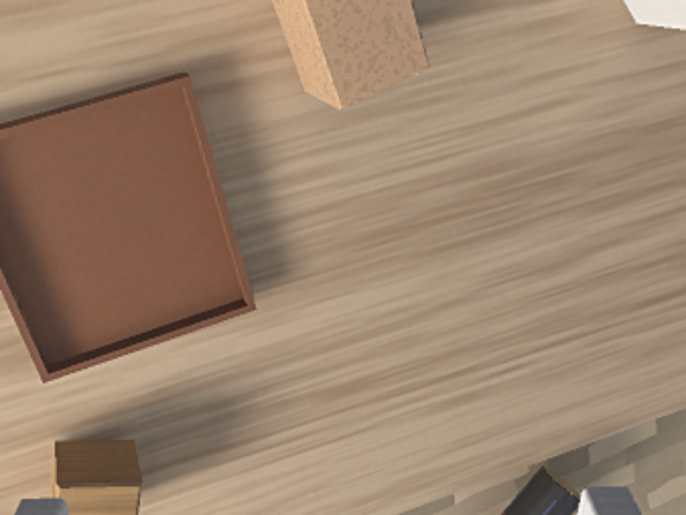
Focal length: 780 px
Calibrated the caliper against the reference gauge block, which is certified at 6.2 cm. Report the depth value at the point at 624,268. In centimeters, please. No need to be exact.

37 cm.

